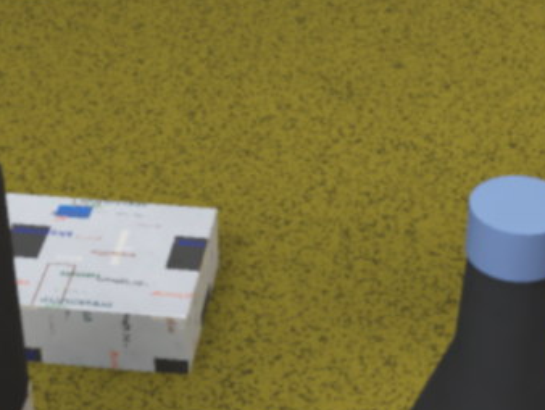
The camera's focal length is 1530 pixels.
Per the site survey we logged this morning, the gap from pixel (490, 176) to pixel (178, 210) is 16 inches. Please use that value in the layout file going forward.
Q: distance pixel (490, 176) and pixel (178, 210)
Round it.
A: 16 inches
